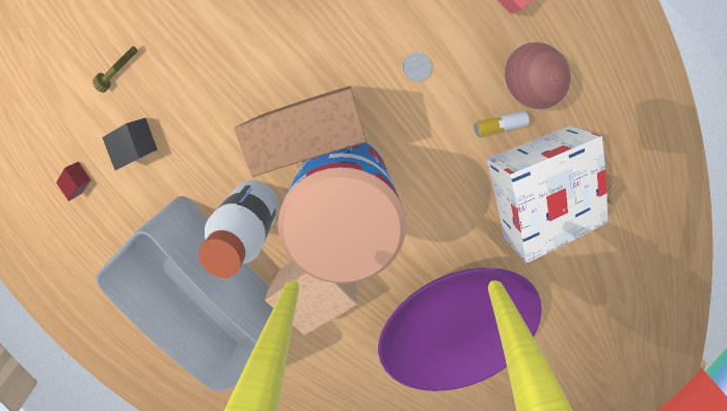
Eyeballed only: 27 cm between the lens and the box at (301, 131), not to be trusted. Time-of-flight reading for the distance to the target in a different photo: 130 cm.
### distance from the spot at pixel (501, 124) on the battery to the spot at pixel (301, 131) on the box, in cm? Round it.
17 cm

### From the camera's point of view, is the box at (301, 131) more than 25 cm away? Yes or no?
no

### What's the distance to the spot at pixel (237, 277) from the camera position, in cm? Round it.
29 cm

